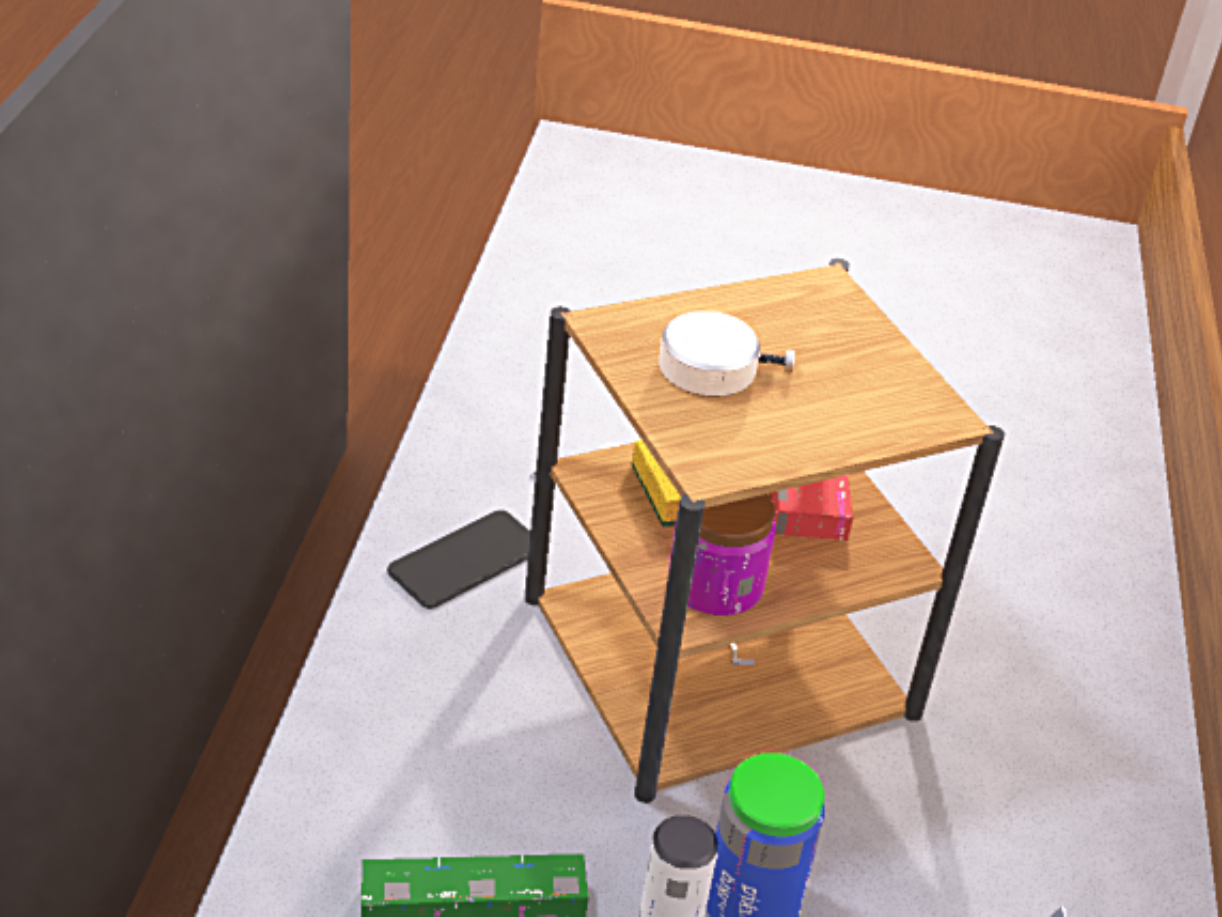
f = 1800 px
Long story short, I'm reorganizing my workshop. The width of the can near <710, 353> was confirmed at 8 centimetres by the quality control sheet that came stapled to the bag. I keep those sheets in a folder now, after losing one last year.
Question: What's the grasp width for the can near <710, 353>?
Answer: 8 centimetres.

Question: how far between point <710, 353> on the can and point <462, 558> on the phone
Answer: 43 centimetres.

